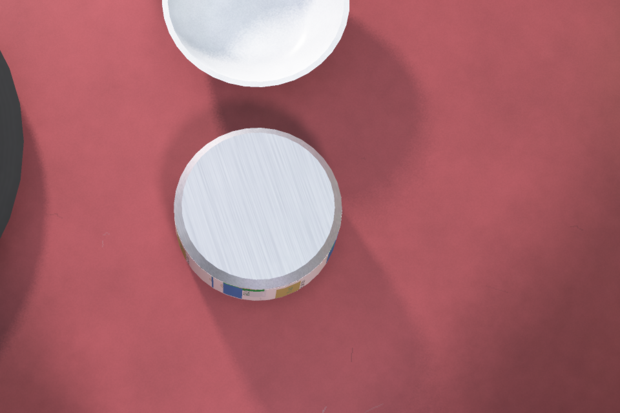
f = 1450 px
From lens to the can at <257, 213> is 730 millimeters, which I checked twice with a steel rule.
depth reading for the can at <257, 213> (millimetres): 730
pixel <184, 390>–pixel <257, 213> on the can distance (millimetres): 98
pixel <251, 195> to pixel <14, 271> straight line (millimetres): 130
